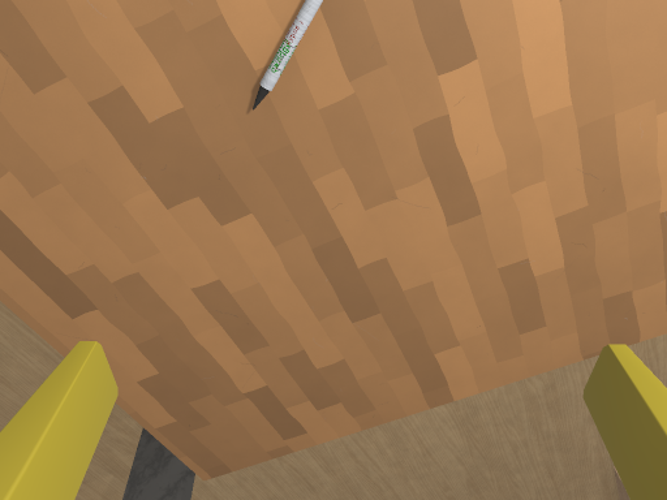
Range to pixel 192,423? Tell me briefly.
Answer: The depth of pixel 192,423 is 48.3 centimeters.
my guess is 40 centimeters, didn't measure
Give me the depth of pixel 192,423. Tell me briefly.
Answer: The camera depth at pixel 192,423 is 48.3 centimeters.
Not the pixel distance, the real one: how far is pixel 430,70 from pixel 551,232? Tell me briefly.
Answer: As the crow flies, pixel 430,70 to pixel 551,232 is 16.2 centimeters.
